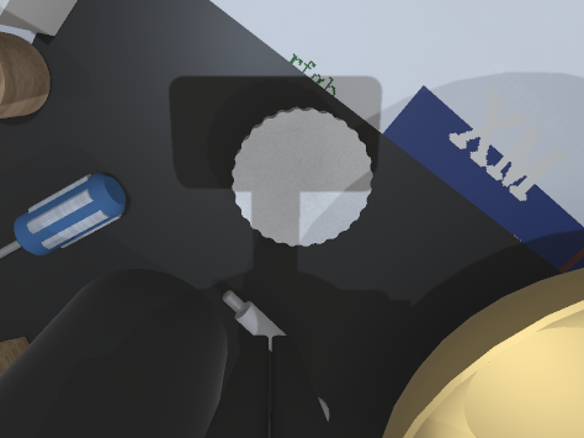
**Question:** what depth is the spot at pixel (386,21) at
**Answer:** About 144mm.

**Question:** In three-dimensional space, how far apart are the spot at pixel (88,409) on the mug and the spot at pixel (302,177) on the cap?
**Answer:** Approximately 100mm.

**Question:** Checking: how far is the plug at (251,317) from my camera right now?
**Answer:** It's about 172mm away.

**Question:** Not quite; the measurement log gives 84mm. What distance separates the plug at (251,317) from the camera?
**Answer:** 84mm.

